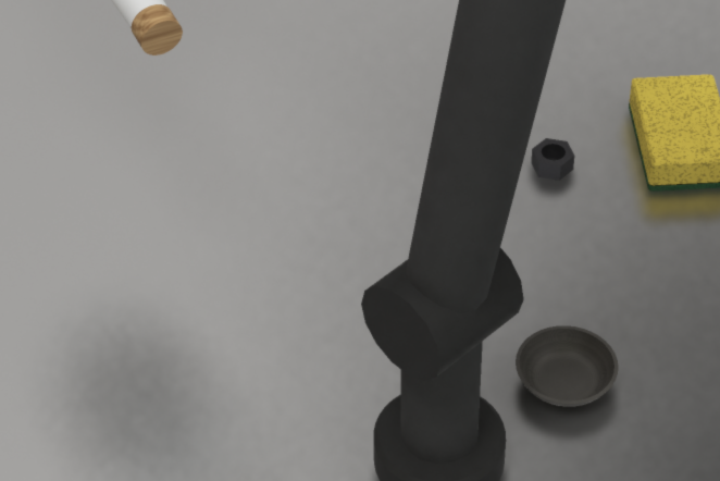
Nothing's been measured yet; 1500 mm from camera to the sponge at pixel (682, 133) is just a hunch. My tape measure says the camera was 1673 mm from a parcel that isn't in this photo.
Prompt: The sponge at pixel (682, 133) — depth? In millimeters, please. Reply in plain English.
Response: Around 1482 mm.

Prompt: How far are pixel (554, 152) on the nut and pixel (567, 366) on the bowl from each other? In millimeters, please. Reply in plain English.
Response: Looks like 239 mm.

